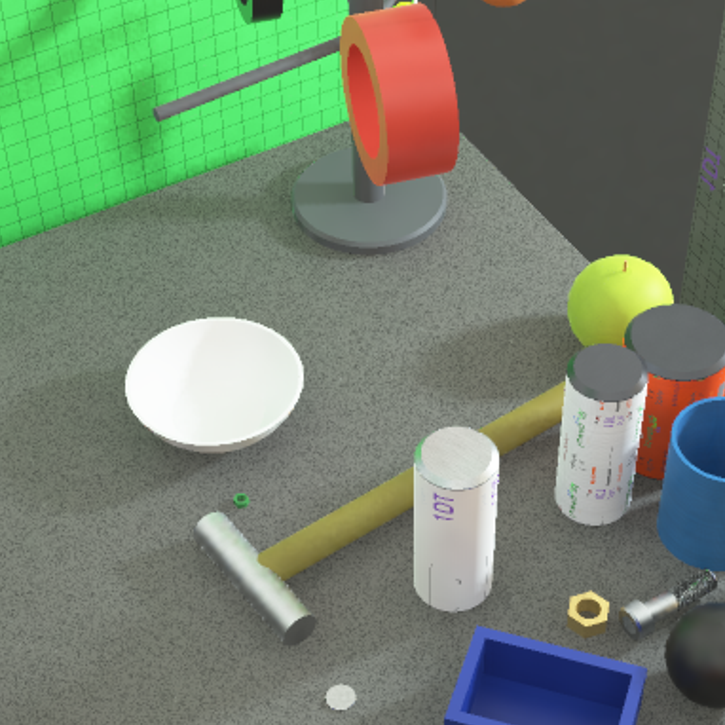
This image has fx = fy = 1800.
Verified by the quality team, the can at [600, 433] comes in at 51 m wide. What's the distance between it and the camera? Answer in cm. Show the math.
51 m can't be right, so I'll go by the picture.
Physical size ≈ 5.1 cm
Edges: (562, 429), (639, 440)
Size in pixels = √((639 - 562)² + (440 - 429)²) = 78 px
Depth = focal length × physical size / size in pixels = 1800 × 5.1 / 78 = 117.7 cm
